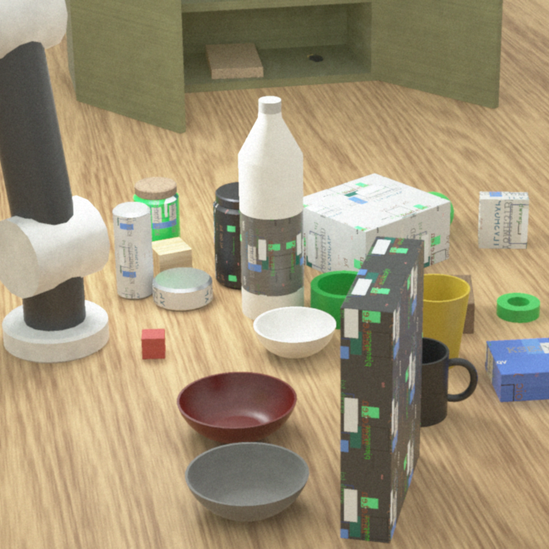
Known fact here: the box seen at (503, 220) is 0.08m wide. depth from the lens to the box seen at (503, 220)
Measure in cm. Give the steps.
Real size ≈ 8.0 cm (from the question)
Edge pixels: (479, 219), (527, 221)
Size in pixels = √((527 − 479)² + (221 − 219)²) = 48 px
Focal length ≈ 1680 px
Depth = focal length × real size ÷ size in pixels = 1680 × 8.0 ÷ 48 = 280.0 cm
